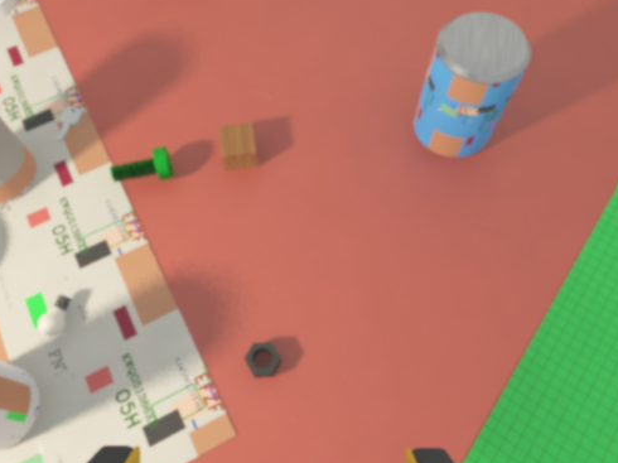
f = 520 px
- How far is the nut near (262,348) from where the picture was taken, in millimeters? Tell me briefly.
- That's 417mm.
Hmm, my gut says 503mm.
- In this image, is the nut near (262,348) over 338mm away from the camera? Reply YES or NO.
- YES.
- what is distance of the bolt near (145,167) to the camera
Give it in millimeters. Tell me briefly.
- Estimated at 479mm.
